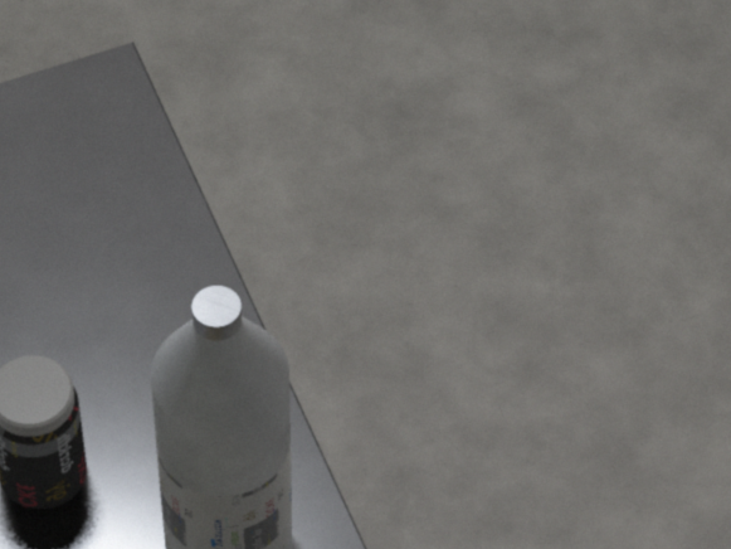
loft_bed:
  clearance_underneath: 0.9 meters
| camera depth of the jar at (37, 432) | 2.07 meters. |
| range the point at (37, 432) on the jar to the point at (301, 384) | 0.96 meters. |
